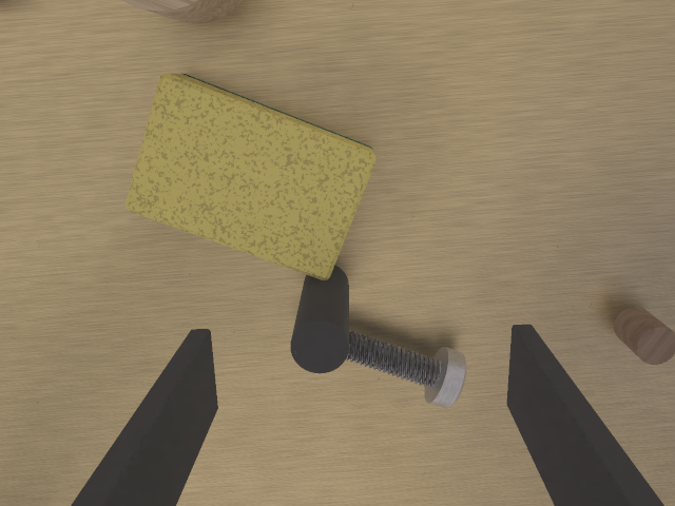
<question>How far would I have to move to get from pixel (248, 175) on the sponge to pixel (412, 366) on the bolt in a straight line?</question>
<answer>Just about 12.6 centimeters.</answer>
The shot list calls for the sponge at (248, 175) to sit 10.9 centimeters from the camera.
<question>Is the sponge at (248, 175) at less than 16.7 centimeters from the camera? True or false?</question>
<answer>false</answer>
